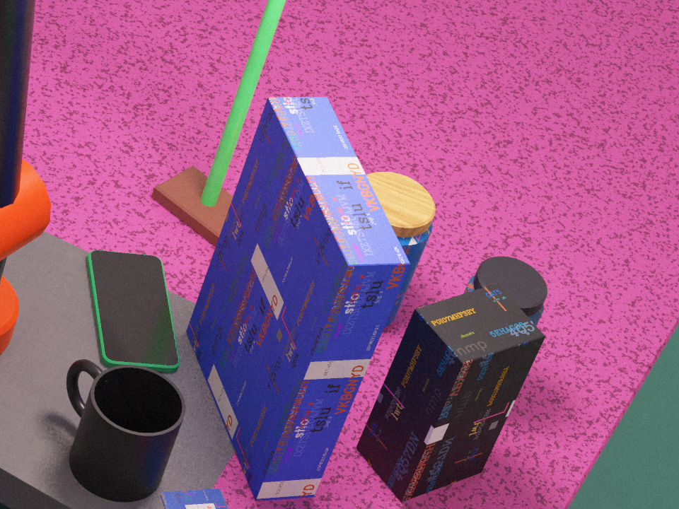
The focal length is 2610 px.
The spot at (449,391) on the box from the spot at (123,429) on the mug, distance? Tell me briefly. approx 0.27 metres
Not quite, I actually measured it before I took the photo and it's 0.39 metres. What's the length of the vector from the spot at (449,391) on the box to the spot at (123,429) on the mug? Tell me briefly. 0.39 metres, going by the figure you gave.
